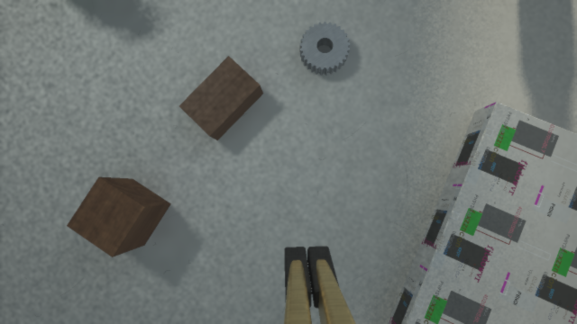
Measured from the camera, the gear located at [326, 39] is 0.233 m away.
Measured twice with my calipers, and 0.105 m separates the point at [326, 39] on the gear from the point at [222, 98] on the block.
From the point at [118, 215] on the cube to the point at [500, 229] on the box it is 0.283 m.
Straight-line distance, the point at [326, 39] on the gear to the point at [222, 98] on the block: 0.105 m.
